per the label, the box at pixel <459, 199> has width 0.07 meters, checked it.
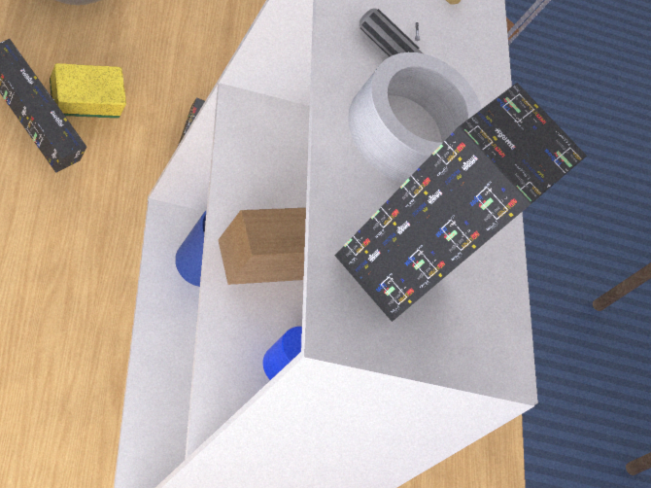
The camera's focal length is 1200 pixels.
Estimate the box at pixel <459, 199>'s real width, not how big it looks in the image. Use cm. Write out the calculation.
Actual size: about 7.0 cm (as stated)
No estimate is needed, so the answer is 7.0 cm.
